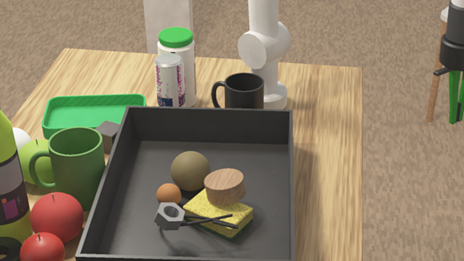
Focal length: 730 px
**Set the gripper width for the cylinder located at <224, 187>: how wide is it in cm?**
6.1 centimeters

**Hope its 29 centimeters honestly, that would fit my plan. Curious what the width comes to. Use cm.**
6.1 centimeters

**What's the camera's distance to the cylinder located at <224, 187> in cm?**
114.2 centimeters

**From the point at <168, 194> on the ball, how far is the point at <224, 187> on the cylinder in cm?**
9.9 centimeters

